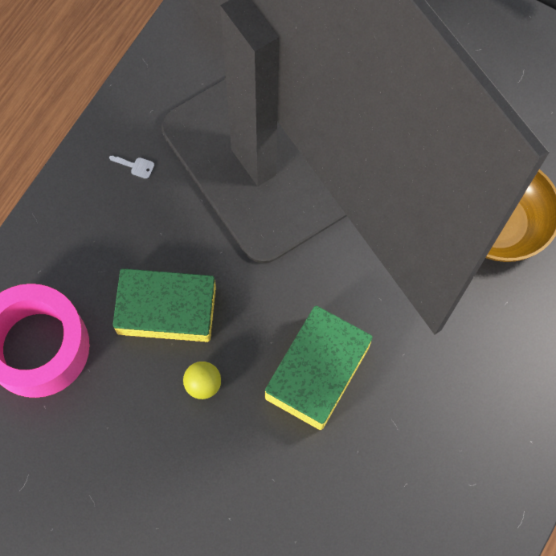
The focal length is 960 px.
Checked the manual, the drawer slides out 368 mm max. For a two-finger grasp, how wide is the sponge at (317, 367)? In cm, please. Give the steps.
Depth ≈ 99.9 cm
Edge pixels: (289, 350), (347, 383)
Apparent span = √((347 − 289)² + (383 − 350)²) = 67 px
Actual span = depth × apparent span / focal length = 99.9 × 67 / 960 = 7.0 cm
